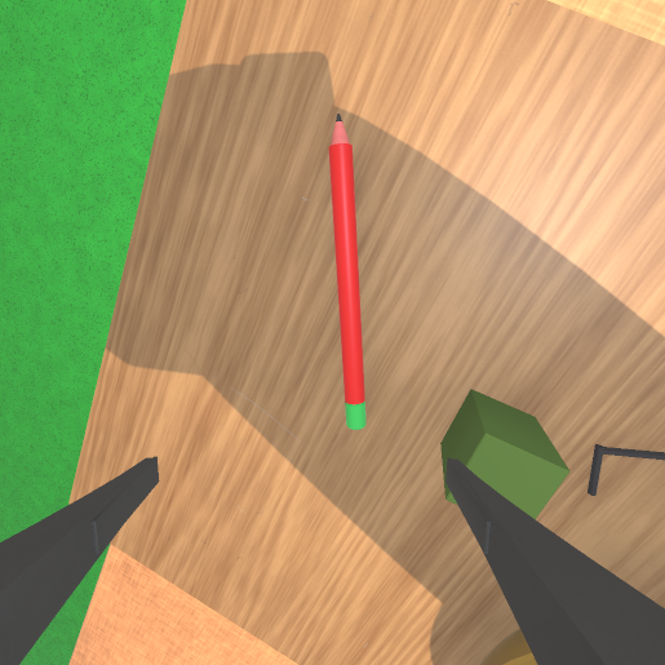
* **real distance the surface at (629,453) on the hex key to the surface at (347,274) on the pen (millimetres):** 153
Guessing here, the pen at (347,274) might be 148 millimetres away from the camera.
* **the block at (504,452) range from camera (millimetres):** 130
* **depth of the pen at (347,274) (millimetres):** 162
